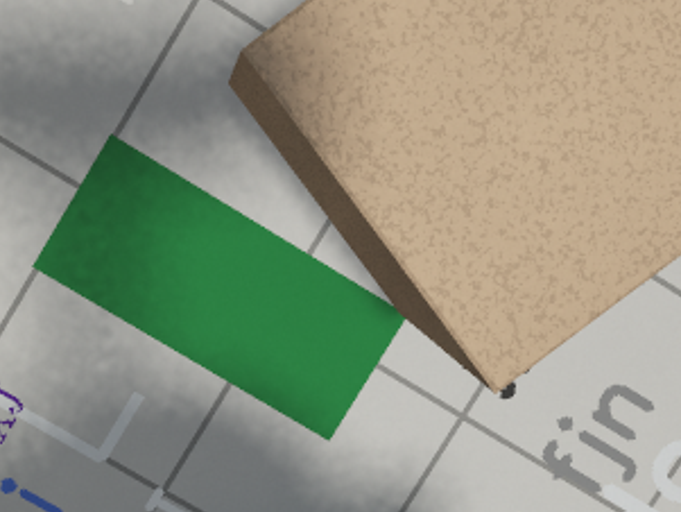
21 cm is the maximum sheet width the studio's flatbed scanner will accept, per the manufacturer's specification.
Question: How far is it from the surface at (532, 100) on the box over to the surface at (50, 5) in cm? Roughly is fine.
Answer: Roughly 13 cm.

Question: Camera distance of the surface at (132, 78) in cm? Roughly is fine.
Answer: It's 27 cm away.

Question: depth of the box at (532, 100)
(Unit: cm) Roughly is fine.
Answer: The camera is 18 cm from the box at (532, 100).

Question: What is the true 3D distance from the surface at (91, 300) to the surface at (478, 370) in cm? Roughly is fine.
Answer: My estimate is 12 cm.

